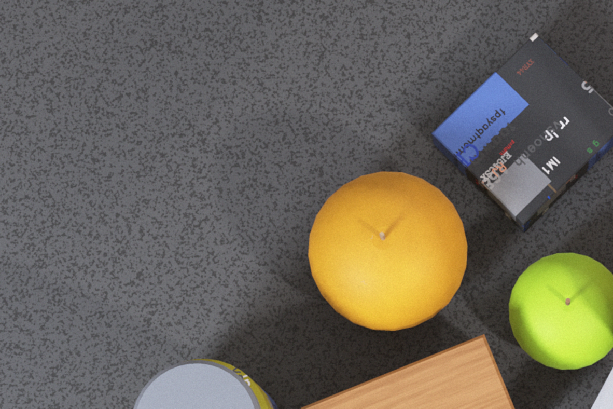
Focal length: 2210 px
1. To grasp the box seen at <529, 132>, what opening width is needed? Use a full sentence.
In reality, the box seen at <529, 132> is 8.2 cm wide.
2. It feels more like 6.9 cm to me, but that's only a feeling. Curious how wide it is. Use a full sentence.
The width across the box seen at <529, 132> works out to 8.2 cm.
